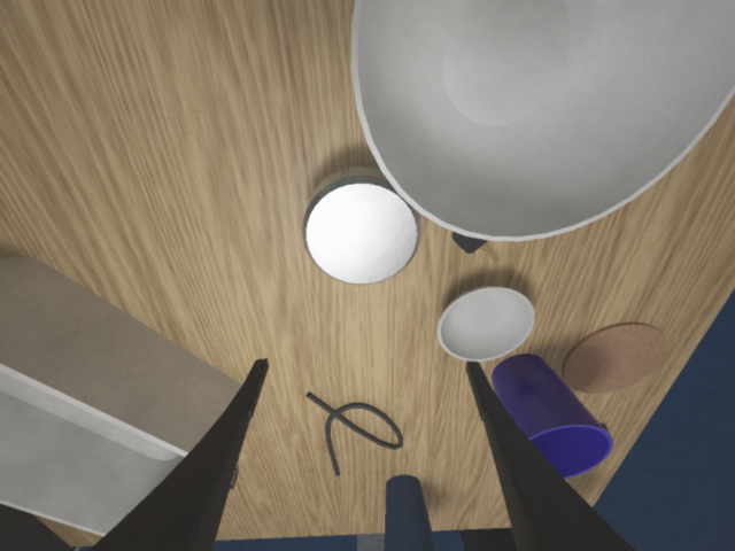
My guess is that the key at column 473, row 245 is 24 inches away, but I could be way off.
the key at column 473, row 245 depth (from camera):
11 inches
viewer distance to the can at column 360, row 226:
9.2 inches
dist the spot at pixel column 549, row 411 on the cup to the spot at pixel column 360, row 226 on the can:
8.7 inches
